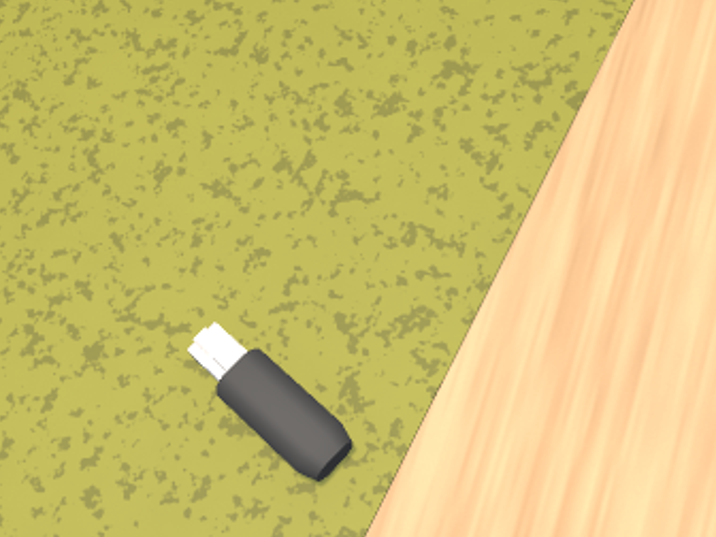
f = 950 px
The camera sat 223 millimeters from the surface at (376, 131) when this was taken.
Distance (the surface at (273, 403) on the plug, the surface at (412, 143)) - 71 millimeters
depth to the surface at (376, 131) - 223 millimeters
